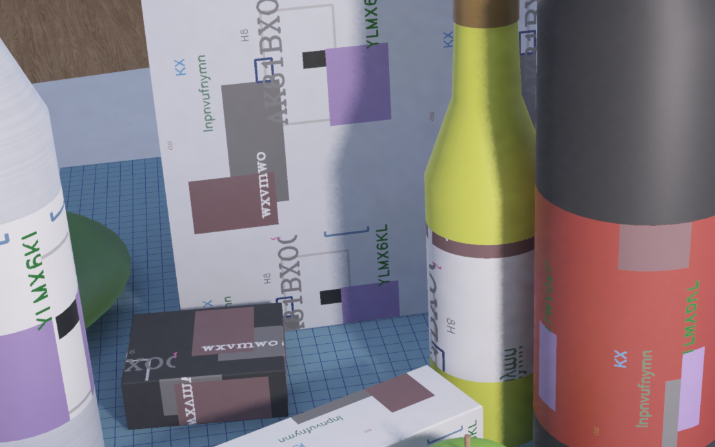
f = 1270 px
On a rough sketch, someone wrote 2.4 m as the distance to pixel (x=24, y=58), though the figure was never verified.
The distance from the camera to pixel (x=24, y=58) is 3.888 m.
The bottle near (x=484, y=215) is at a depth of 0.582 m.
